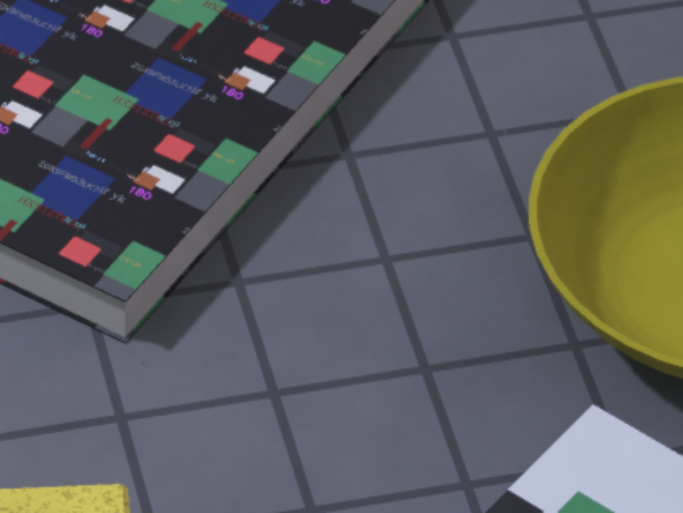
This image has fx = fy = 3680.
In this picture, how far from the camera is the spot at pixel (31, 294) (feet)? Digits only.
4.5
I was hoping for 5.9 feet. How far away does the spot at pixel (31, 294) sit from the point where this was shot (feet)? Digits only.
4.5
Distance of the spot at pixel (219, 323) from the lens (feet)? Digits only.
4.5
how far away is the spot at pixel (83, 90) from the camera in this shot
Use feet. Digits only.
4.6
